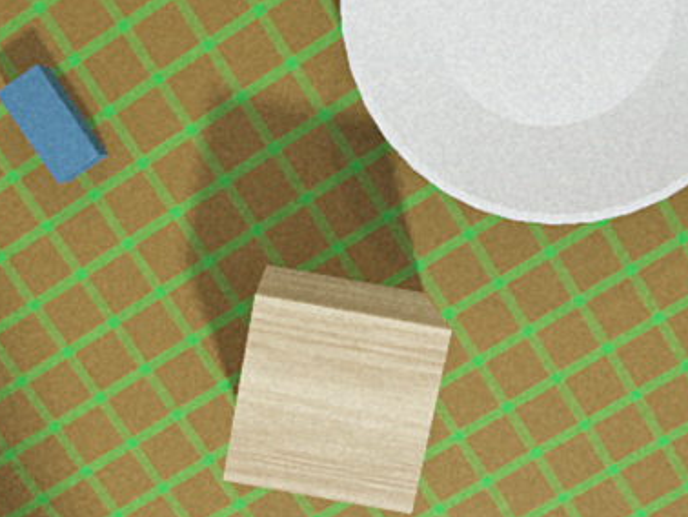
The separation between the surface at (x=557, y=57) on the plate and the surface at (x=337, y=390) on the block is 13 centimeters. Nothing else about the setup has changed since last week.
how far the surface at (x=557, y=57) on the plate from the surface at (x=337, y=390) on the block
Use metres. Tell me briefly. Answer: Straight line: 0.13 meters.
